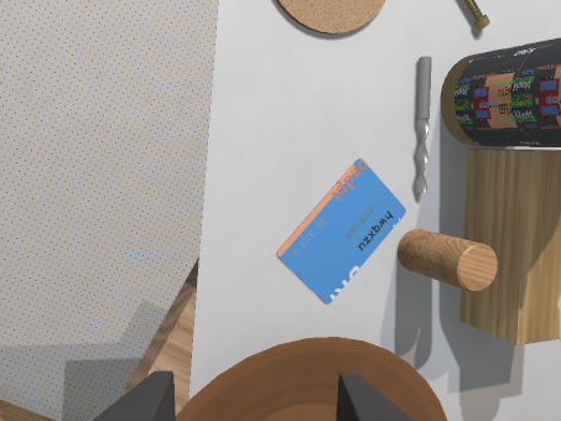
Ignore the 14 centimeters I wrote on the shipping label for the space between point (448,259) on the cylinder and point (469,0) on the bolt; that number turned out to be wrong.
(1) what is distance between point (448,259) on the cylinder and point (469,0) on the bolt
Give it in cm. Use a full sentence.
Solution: As the crow flies, point (448,259) on the cylinder to point (469,0) on the bolt is 17.8 centimeters.
